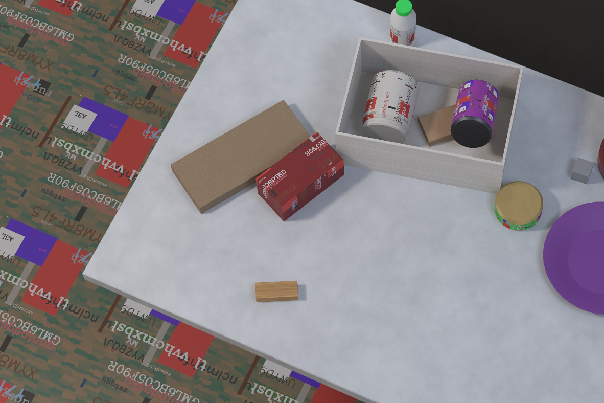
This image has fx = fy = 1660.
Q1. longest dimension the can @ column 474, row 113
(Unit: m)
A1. around 0.12 m

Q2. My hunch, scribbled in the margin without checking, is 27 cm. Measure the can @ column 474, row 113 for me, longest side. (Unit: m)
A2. around 0.12 m

